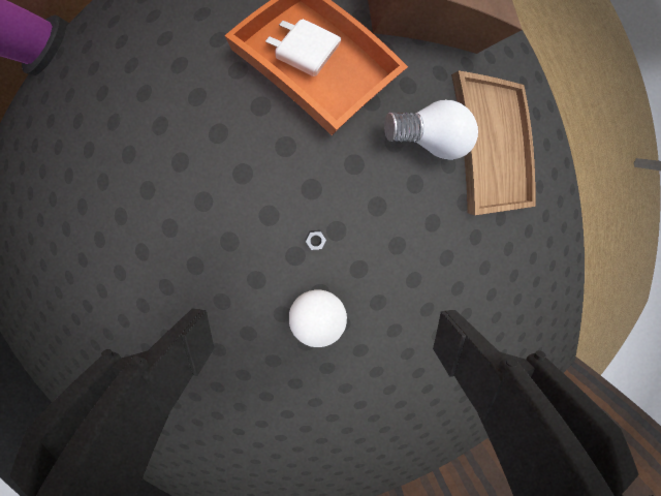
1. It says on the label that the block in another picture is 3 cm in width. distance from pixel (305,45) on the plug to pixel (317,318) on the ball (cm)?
Approximately 23 cm
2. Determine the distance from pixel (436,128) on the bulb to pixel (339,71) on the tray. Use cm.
Approximately 10 cm
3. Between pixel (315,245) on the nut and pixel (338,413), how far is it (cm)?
Approximately 24 cm
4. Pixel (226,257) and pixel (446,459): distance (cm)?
Approximately 63 cm
